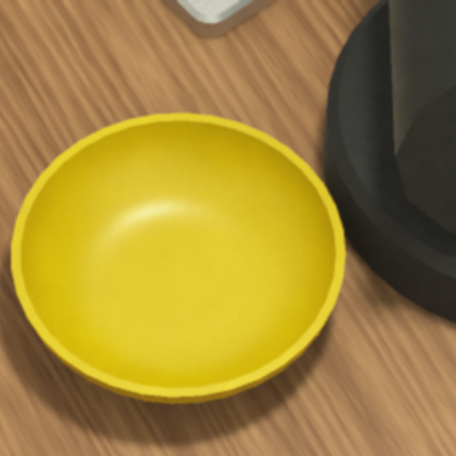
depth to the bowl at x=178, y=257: 73.4 cm
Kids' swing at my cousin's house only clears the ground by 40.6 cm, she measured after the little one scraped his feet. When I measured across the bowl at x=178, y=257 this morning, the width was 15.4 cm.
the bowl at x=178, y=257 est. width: 15.4 cm
